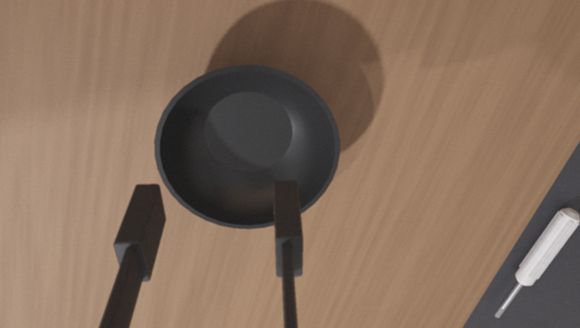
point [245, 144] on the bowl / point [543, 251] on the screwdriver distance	9 in
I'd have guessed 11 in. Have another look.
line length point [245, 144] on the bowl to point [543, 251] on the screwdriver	9 in
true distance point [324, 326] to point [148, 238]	10 in
